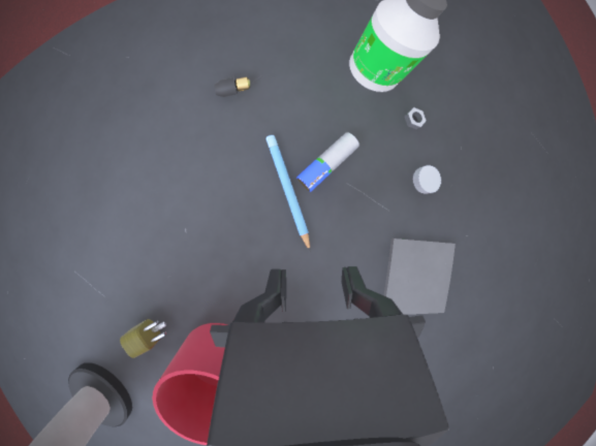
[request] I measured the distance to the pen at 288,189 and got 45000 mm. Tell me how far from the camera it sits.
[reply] I think there's been a mix-up: it looks like 247 mm, not 45000 mm.
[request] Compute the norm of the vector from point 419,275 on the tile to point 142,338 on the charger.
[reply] About 281 mm
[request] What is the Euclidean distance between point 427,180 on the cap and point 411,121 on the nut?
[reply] About 64 mm
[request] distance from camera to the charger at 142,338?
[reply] About 209 mm
